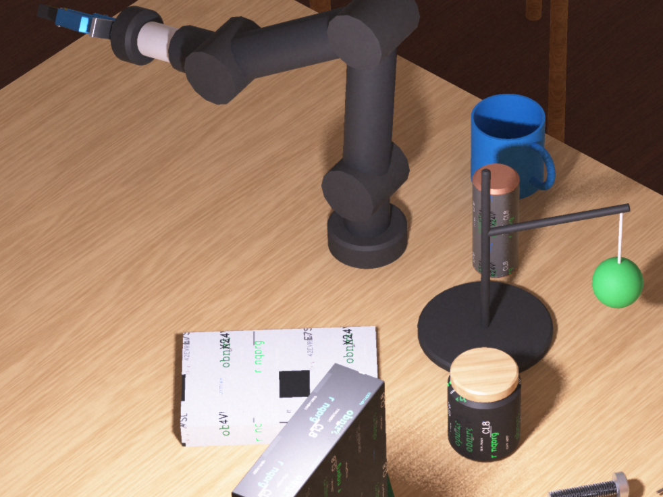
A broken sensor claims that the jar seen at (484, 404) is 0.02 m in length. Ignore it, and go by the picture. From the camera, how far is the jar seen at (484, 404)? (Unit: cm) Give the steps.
True size ≈ 12.1 cm
Edges: (484, 348), (484, 460)
Size in the image = 460 - 348 = 112 px
Focal length ≈ 2970 px
Depth = focal length × true size / size in the image = 2970 × 12.1 / 112 = 320.9 cm
